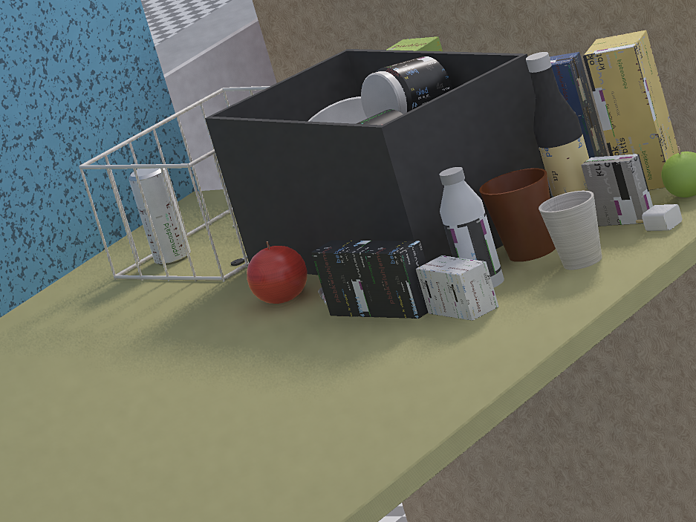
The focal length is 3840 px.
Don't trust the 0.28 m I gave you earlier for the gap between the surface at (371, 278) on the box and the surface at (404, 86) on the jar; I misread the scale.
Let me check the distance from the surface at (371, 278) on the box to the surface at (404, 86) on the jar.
0.34 m
